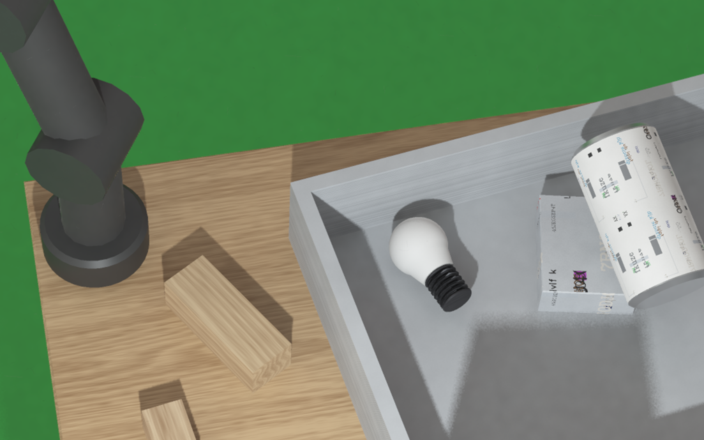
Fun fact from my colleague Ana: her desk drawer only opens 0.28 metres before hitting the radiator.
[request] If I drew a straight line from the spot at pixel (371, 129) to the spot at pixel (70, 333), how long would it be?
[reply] It's about 1.18 metres.
